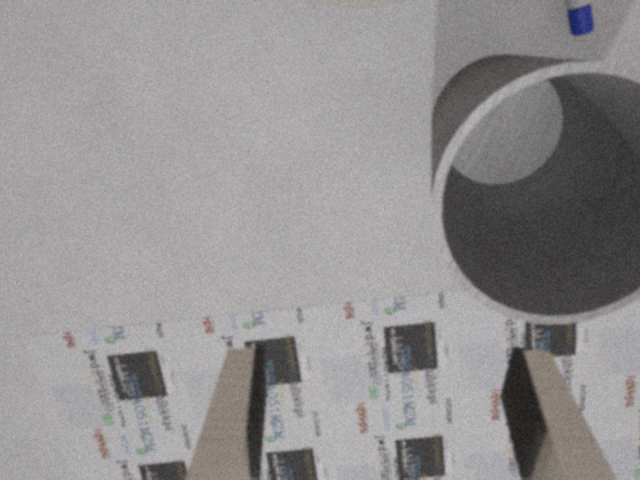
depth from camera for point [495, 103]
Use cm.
19.1 centimeters
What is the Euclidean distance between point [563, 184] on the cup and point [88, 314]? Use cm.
22 centimeters
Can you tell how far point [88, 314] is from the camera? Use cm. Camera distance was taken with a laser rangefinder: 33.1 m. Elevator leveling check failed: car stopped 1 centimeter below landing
It looks closer to 33.1 centimeters, so I'd double-check that 33.1 m.
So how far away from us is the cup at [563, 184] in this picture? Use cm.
27.4 centimeters
